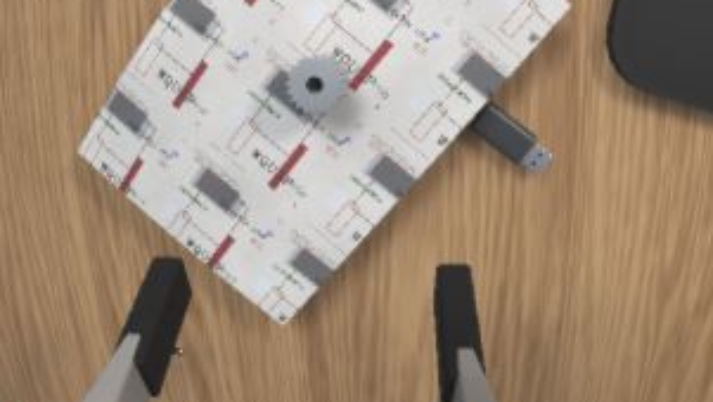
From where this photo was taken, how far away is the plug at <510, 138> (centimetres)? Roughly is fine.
Roughly 26 cm.

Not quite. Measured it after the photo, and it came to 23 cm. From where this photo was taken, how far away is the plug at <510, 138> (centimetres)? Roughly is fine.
23 cm.

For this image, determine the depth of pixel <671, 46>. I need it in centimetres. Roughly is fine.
Roughly 21 cm.

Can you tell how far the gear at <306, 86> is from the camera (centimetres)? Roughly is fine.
Roughly 20 cm.

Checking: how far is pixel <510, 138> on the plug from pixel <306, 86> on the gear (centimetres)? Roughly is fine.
Roughly 9 cm.

